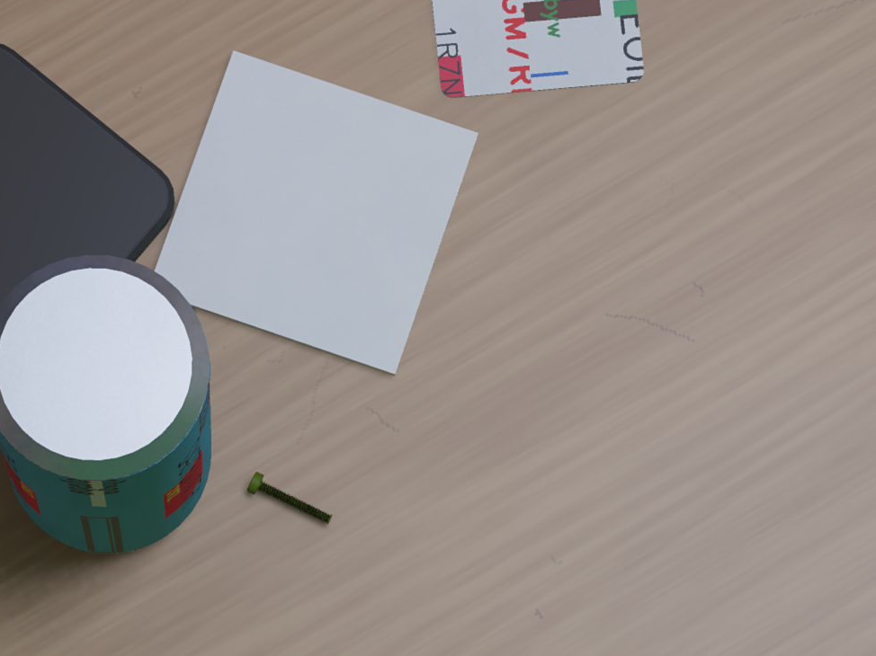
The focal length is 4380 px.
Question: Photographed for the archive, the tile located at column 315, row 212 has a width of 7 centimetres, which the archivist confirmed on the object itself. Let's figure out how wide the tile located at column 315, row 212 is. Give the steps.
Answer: Actual span ≈ 7.0 cm, as given
No estimate is needed, so the answer is 7.0 cm.
